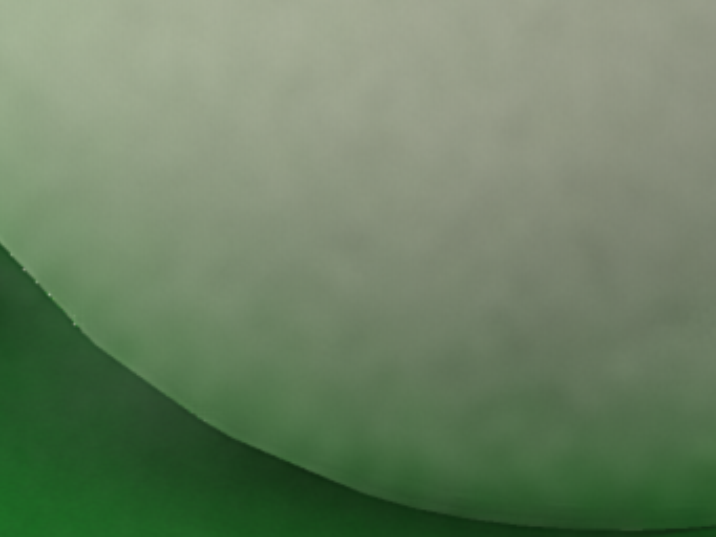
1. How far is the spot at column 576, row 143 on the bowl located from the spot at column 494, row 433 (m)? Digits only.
0.038
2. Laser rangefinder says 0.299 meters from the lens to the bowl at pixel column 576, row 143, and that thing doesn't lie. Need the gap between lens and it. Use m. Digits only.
0.299
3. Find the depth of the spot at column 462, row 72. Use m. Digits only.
0.298
